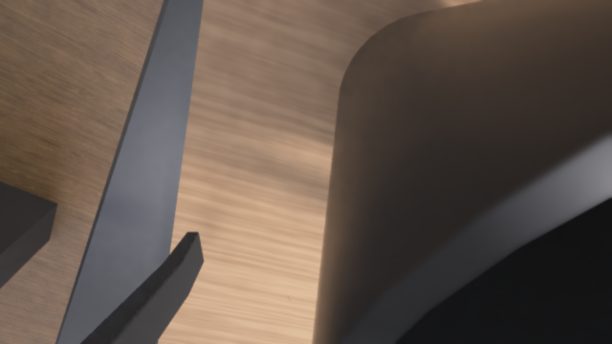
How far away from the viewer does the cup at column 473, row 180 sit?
16 mm.
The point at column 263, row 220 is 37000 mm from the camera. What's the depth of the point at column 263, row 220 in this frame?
37000 mm can't be right. It looks like about 126 mm.
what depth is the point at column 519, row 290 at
69 mm.
